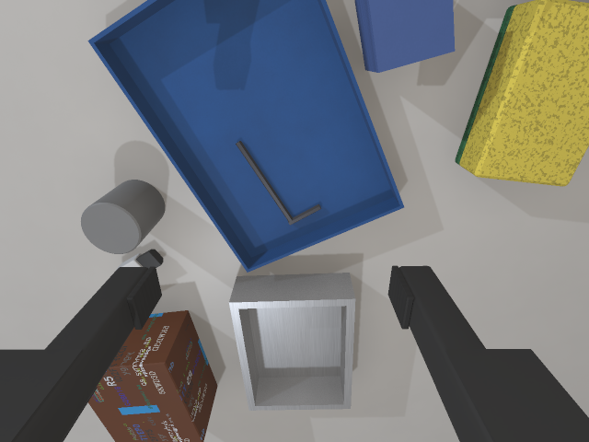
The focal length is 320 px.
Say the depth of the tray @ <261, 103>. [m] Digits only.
0.2
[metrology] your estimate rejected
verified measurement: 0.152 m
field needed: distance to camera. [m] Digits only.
0.152
